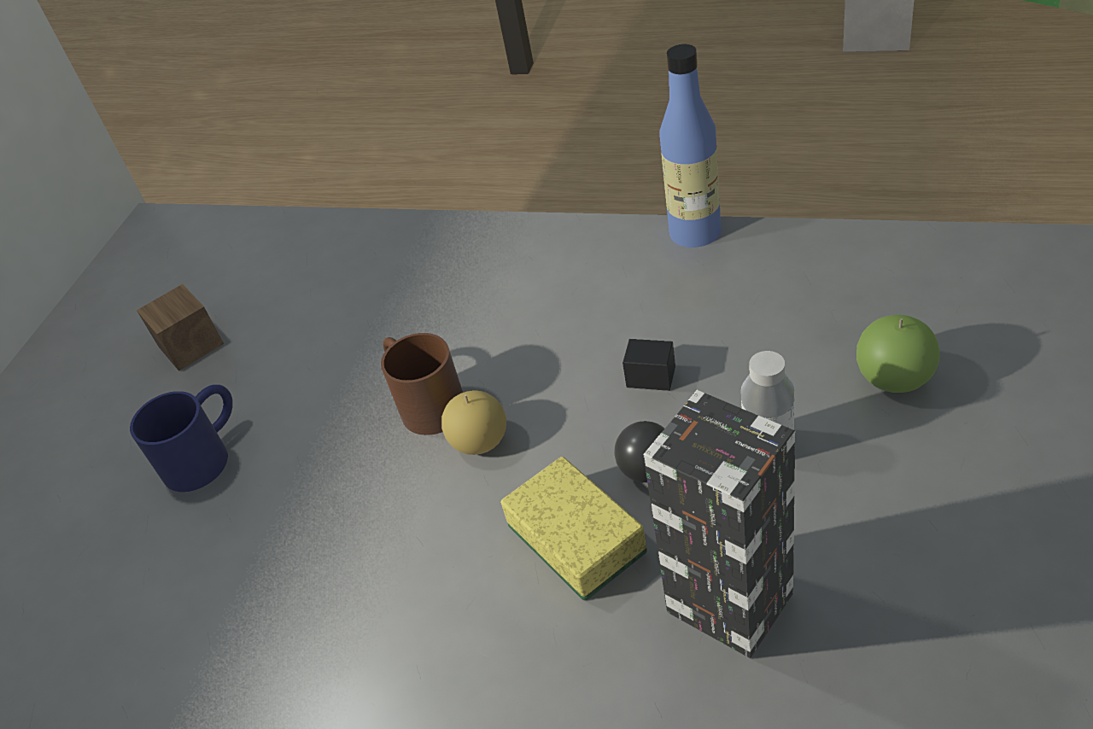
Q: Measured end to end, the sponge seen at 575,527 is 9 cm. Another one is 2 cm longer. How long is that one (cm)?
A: Going by the figure you gave, it's 11 cm.
